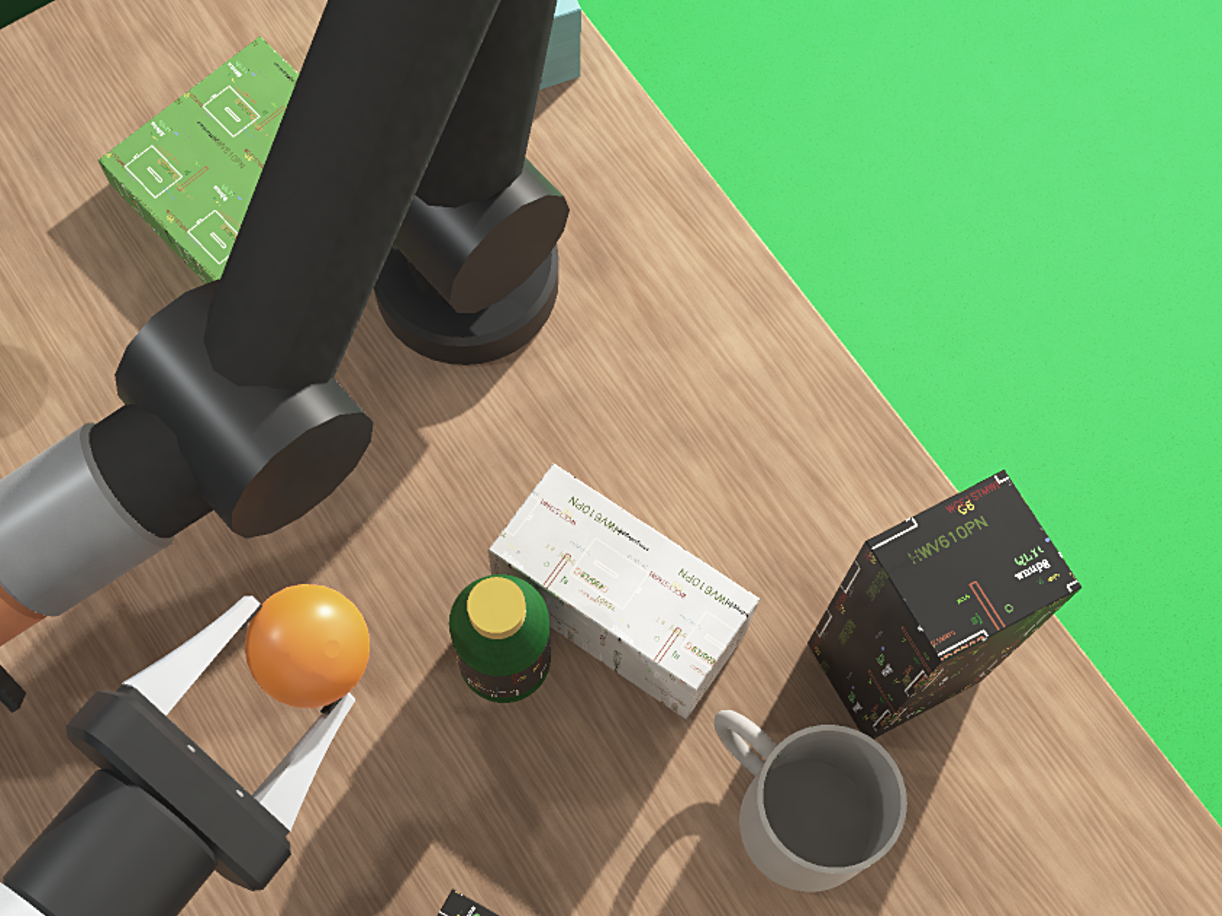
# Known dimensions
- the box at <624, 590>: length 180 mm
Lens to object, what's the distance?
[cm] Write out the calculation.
Actual size ≈ 18.0 cm (as stated)
Endpoints: (514, 517), (726, 661)
Size in the image = √((726 − 514)² + (661 − 517)²) = 256 px
Focal length ≈ 1600 px
Distance from the camera = focal length × actual size ÷ size in the image = 1600 × 18.0 ÷ 256 = 112.5 cm
